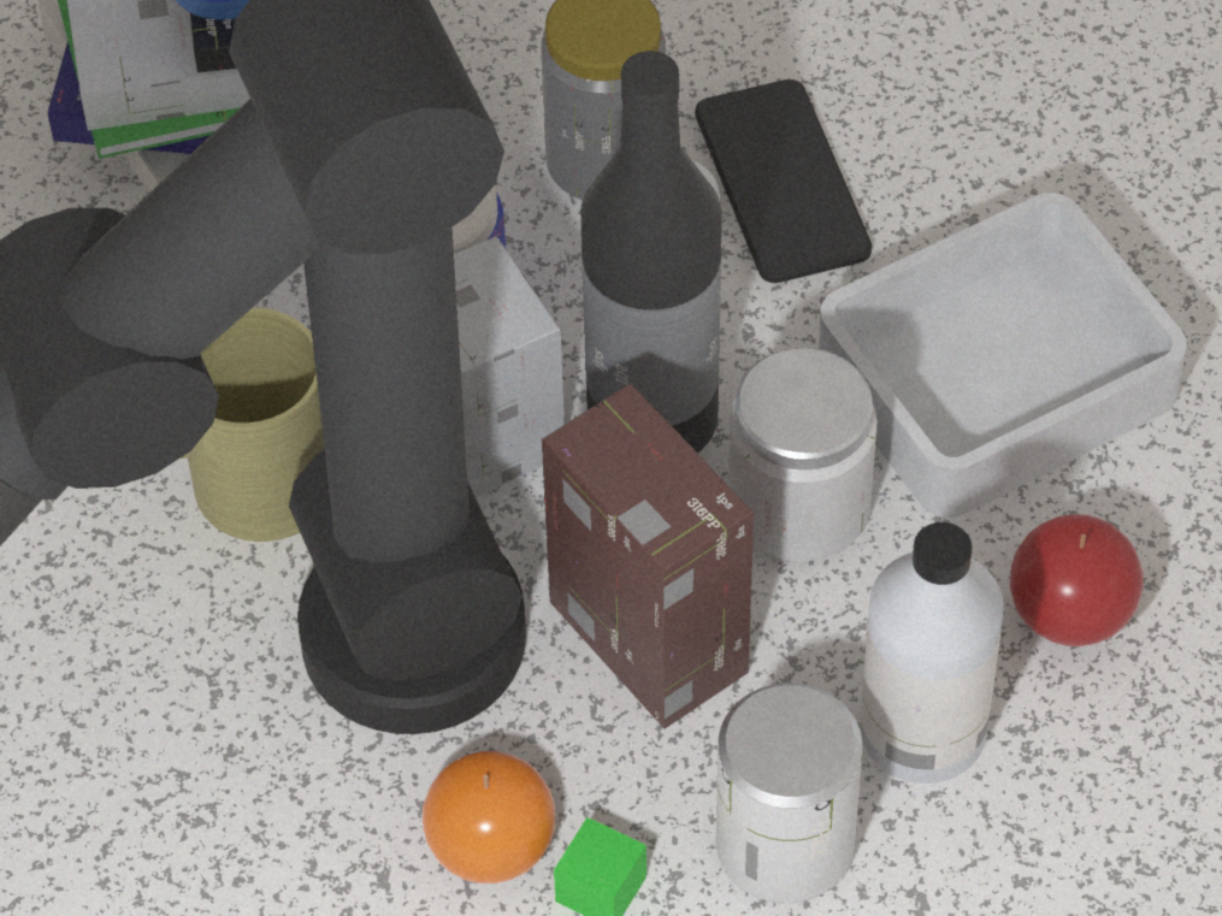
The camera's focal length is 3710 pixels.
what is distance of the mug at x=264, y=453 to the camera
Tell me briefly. Somewhere near 6.6 ft.
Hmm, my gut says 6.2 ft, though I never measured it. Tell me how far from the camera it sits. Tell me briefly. It's roughly 6.6 ft from the lens.
